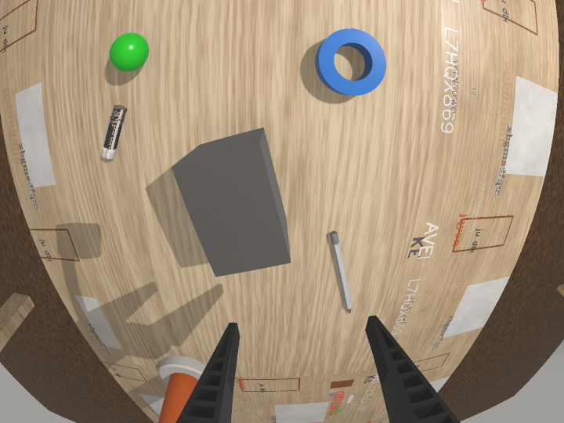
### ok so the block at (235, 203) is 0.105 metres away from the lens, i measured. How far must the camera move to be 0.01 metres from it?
0.095 metres

